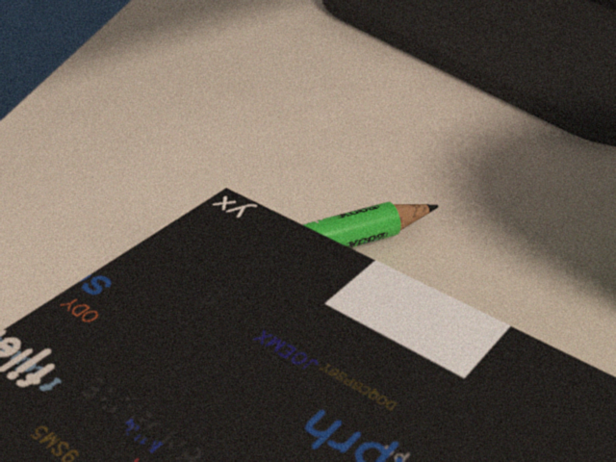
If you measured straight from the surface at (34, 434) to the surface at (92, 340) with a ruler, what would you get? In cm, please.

Approximately 2.3 cm.

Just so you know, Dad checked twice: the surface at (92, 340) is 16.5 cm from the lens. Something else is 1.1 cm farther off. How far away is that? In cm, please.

17.6 cm.

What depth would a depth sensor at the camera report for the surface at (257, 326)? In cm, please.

Approximately 16.9 cm.

